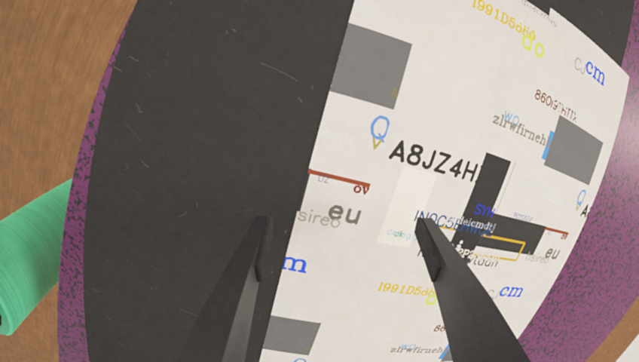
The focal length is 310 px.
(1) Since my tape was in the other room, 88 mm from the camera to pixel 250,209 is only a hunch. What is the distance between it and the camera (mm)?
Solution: About 152 mm.
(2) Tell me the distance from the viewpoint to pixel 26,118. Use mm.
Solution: About 913 mm.
